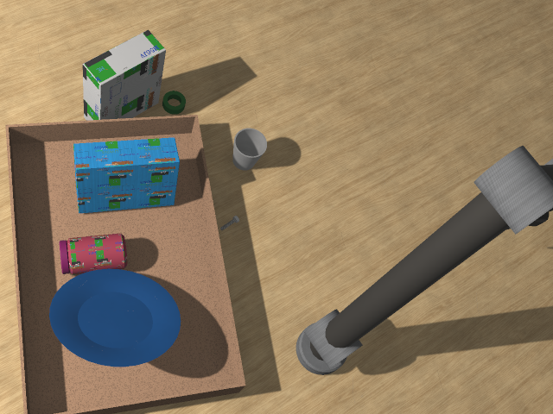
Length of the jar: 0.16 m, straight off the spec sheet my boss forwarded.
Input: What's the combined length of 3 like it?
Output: 0.48 m
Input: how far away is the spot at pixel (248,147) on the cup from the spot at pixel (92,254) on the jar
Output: 0.57 m
